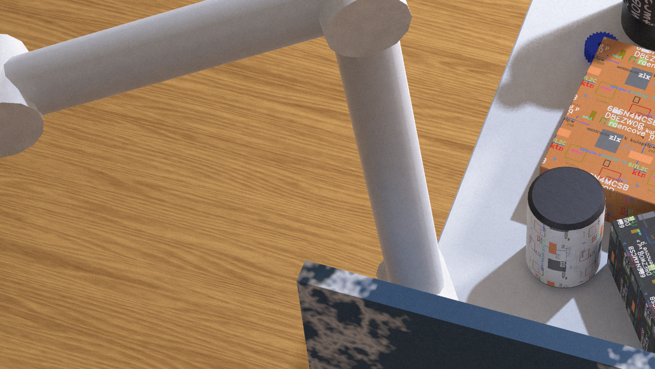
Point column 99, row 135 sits 2.84 metres from the camera.
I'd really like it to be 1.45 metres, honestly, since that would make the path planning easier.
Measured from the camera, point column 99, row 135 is 2.84 metres away.
